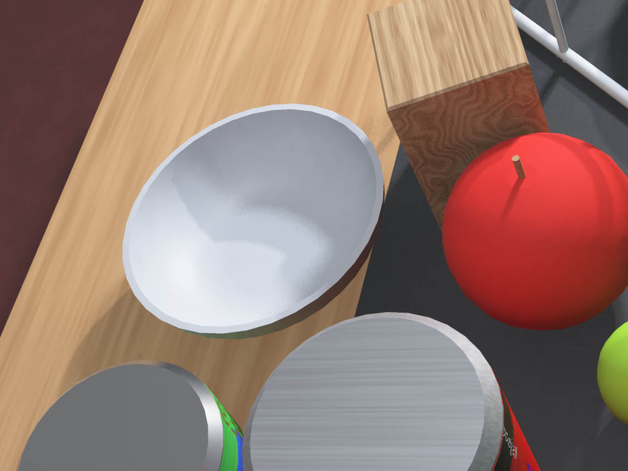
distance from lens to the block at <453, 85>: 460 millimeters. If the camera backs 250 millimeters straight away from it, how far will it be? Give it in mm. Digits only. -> 710
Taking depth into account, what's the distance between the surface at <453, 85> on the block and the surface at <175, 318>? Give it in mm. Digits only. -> 147
